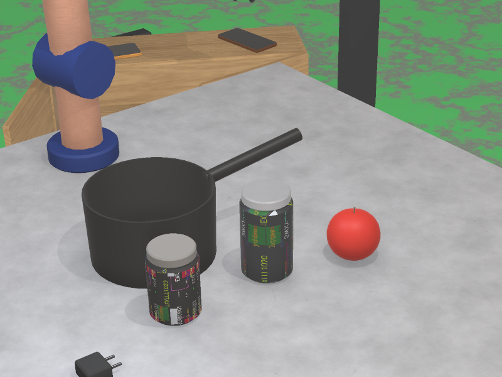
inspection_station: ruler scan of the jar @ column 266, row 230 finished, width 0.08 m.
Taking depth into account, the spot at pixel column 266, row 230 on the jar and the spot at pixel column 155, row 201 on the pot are 0.28 m apart.
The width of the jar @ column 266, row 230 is 0.08 m.
